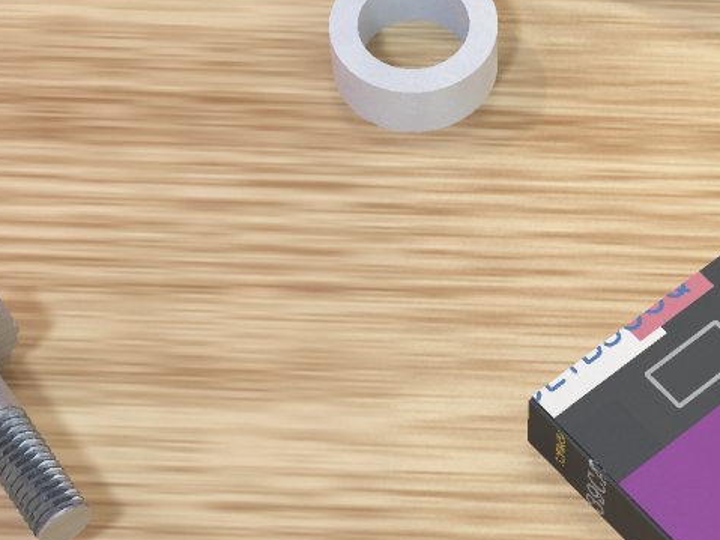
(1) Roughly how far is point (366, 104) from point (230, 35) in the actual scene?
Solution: 2 in
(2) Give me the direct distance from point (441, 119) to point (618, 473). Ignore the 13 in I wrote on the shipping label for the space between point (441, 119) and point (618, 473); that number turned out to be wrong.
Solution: 5.2 in
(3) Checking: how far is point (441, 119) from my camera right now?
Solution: 29.5 in
